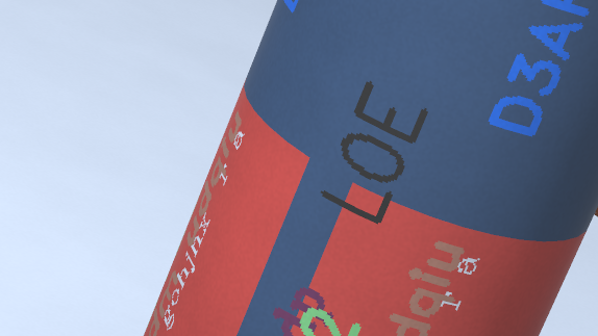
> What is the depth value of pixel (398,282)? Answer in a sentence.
The camera depth at pixel (398,282) is 43.9 centimetres.
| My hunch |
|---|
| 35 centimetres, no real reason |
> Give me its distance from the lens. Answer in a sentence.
The distance between the lens and pixel (398,282) is 43.9 centimetres.
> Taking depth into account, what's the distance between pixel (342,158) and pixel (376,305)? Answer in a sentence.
Measured point to point, pixel (342,158) and pixel (376,305) are 2.6 centimetres apart.
